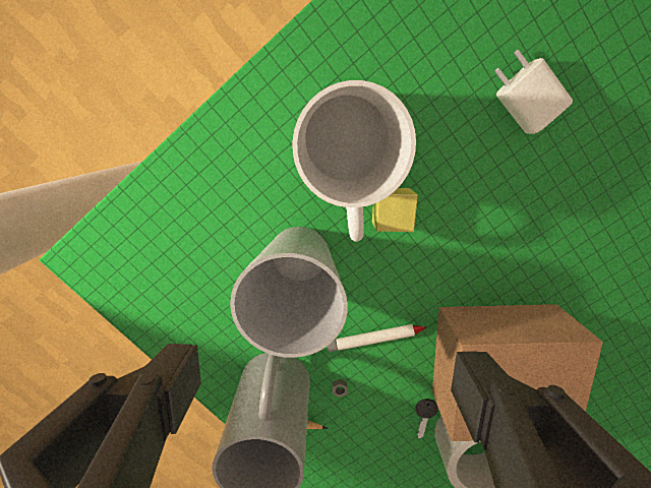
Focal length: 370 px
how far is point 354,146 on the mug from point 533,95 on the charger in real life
0.148 meters

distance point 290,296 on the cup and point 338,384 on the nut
0.131 meters

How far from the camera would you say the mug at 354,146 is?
0.327 meters

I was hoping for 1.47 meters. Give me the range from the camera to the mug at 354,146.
0.327 meters

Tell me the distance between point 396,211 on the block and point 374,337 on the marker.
0.14 meters

